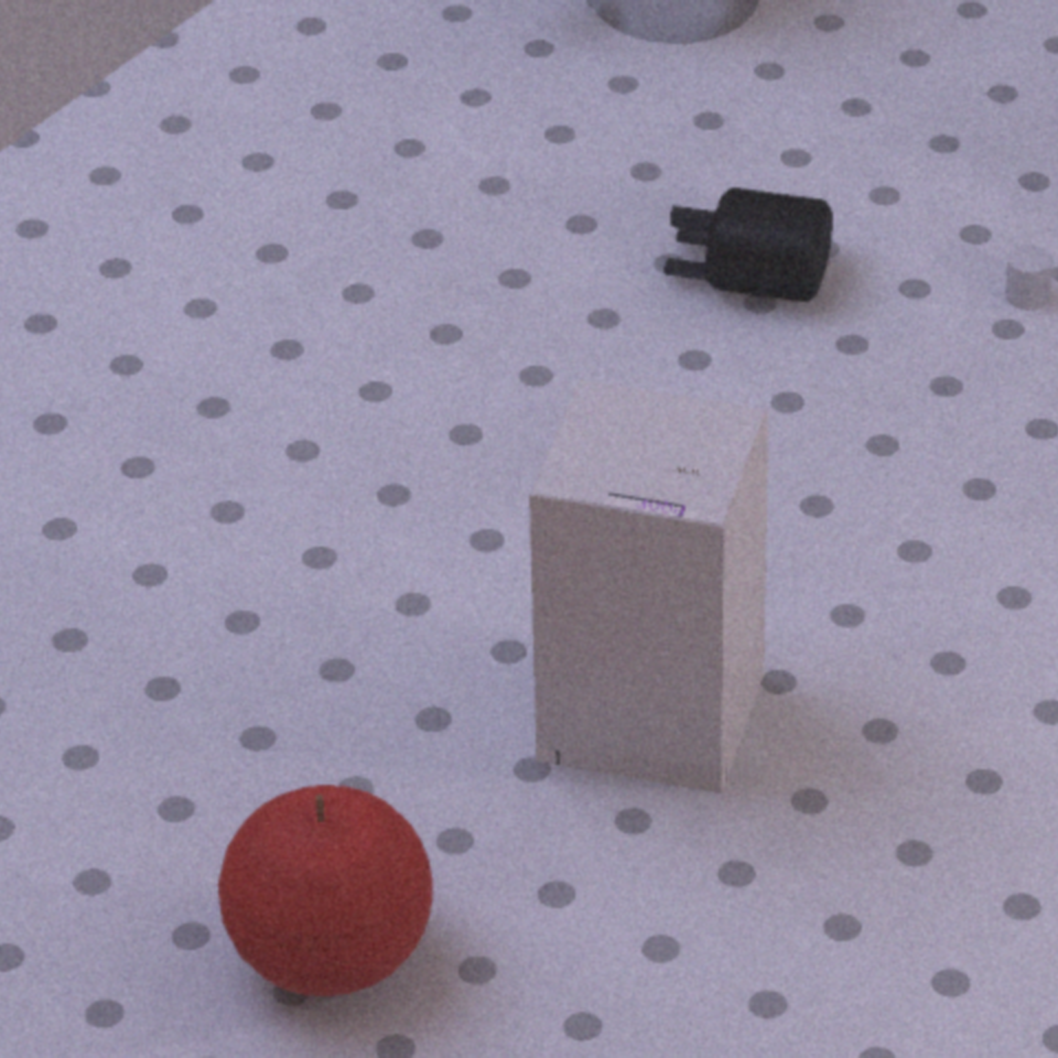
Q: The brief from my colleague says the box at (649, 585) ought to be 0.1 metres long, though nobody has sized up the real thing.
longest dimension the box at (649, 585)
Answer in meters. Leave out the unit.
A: 0.14
